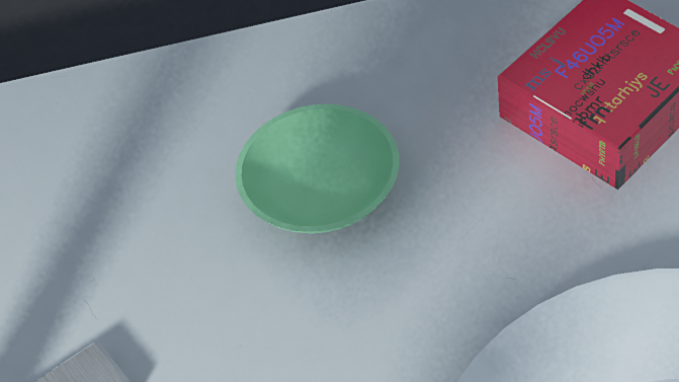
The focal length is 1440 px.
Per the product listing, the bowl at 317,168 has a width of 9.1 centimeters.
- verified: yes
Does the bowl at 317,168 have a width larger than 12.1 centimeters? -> no
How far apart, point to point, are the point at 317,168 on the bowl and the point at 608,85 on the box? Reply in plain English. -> I get 17.4 centimeters.
